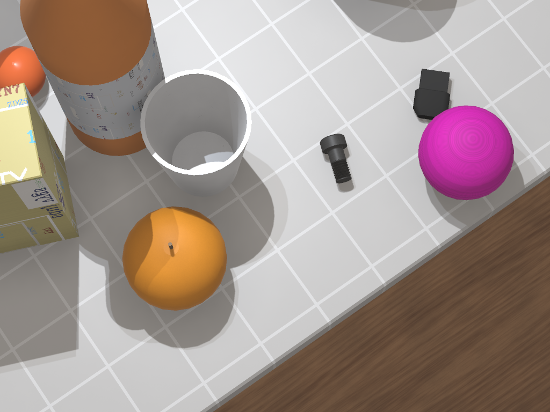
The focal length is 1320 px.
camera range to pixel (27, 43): 98.9 centimetres
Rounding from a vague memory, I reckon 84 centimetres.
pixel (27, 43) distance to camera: 98.9 centimetres
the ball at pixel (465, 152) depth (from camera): 89.8 centimetres
